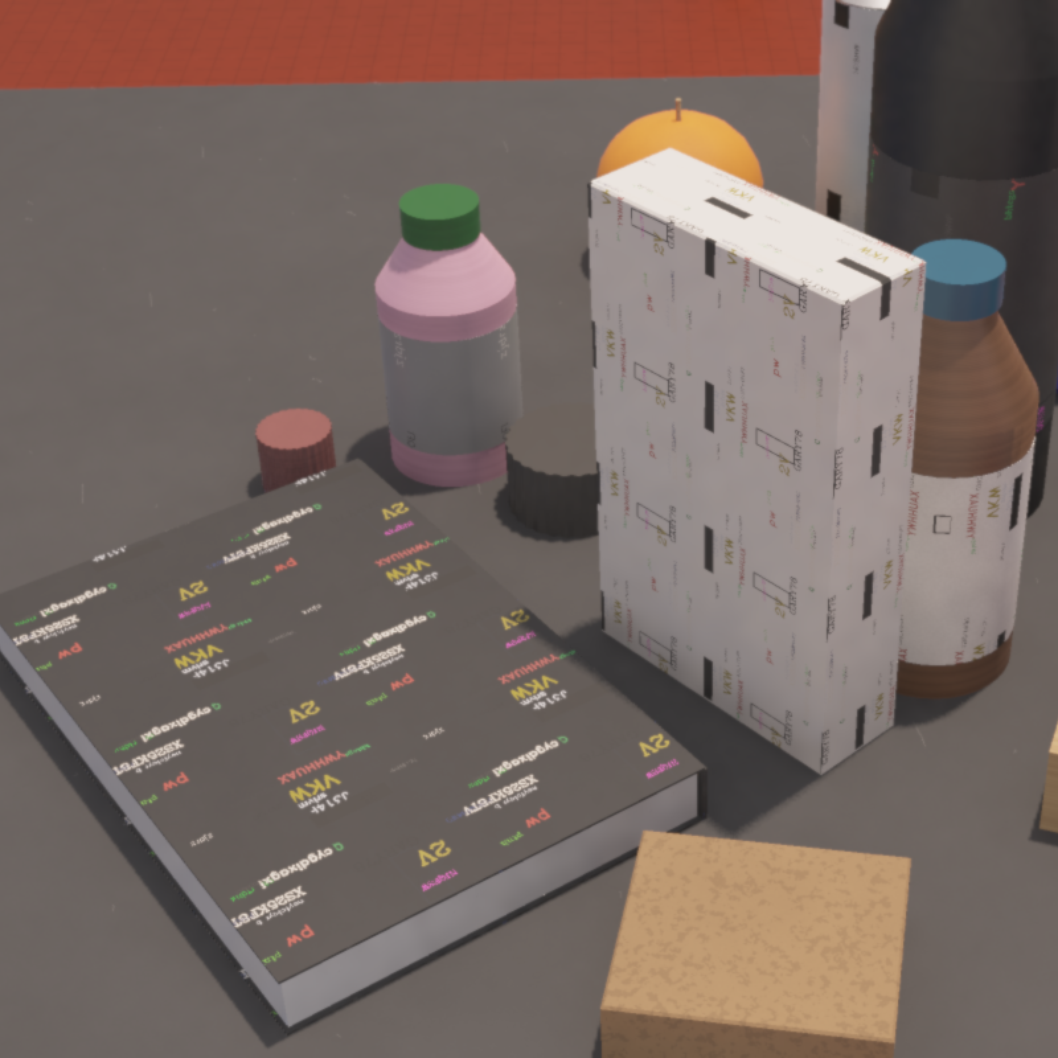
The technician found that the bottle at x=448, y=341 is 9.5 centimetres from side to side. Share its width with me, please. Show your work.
True size = 9.5 cm, as given
So the width is 9.5 cm.
